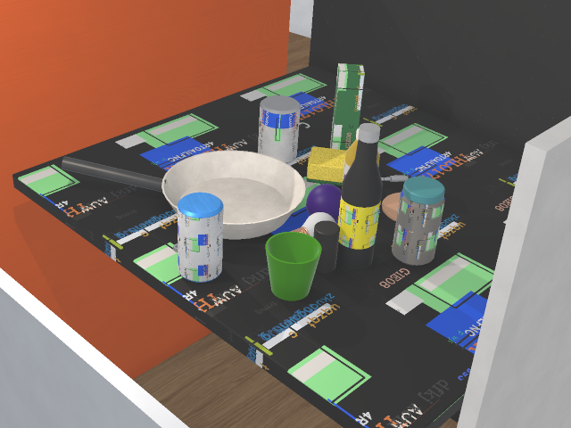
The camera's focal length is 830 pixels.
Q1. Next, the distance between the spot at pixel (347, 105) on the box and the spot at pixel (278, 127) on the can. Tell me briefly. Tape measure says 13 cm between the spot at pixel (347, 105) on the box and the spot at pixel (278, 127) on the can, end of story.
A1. 13 cm

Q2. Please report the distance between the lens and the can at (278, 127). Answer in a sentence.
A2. It's 150 cm away.

